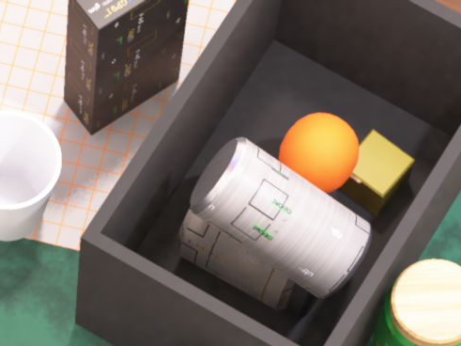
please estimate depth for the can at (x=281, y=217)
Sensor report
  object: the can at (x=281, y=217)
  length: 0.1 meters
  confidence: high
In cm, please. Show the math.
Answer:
True span = 10.0 cm (given)
Edges: (207, 167), (356, 268)
Span in pixels = √((356 - 207)² + (268 - 167)²) = 180 px
Focal length ≈ 2970 px
Depth = focal length · true span / span in pixels = 2970 · 10.0 / 180 = 165.0 cm
